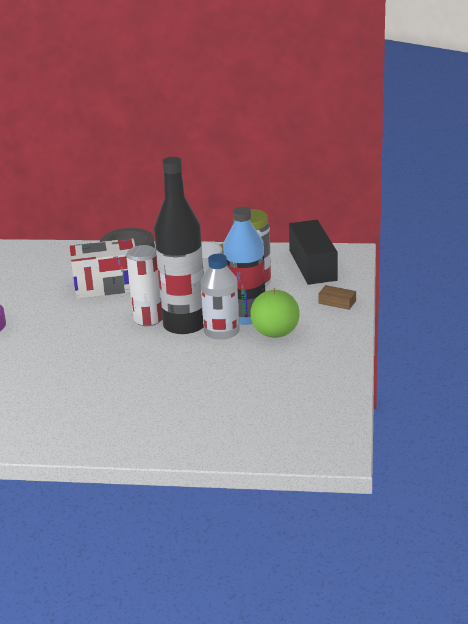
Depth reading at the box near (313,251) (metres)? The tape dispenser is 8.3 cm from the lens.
Approximately 1.99 meters
